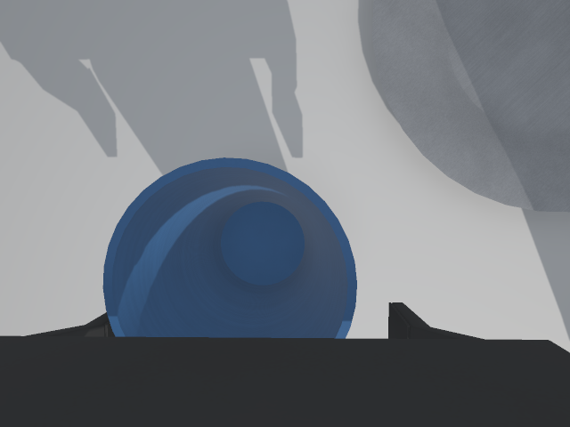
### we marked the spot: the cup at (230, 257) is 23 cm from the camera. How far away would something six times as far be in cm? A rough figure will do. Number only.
138

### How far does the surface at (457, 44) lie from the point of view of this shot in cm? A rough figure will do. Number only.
22

